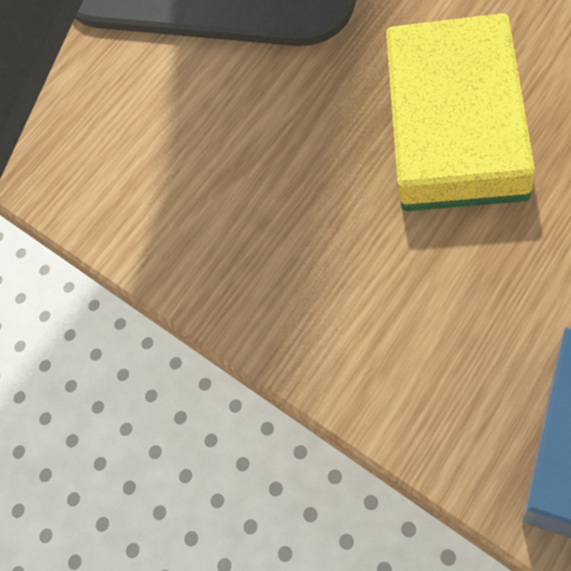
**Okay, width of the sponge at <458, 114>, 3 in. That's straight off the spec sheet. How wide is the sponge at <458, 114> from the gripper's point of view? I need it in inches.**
3 in

